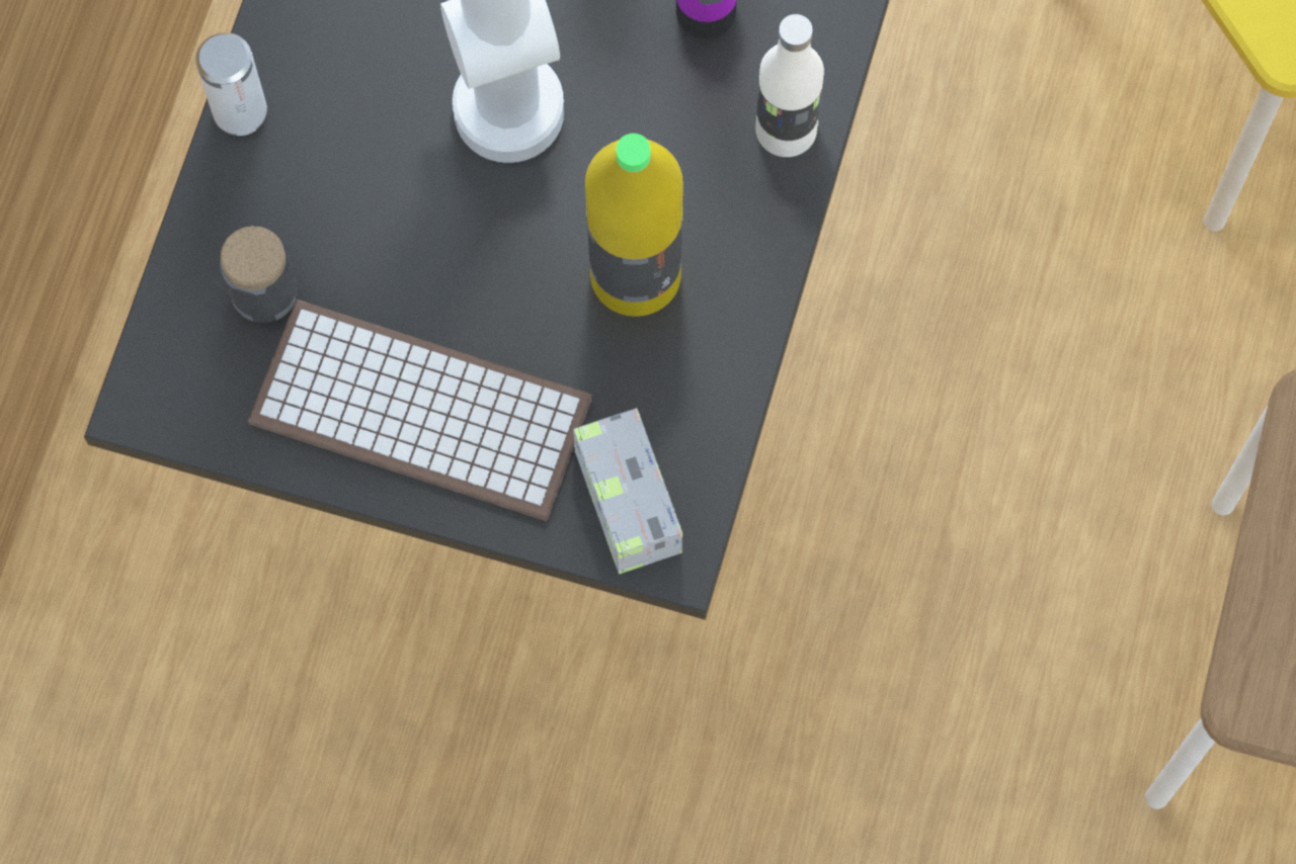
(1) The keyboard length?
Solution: 0.3 meters
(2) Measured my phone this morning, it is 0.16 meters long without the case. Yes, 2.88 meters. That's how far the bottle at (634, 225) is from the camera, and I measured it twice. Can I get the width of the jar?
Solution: 0.06 meters
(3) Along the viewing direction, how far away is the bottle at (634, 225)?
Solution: 2.88 meters
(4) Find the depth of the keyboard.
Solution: 3.06 meters
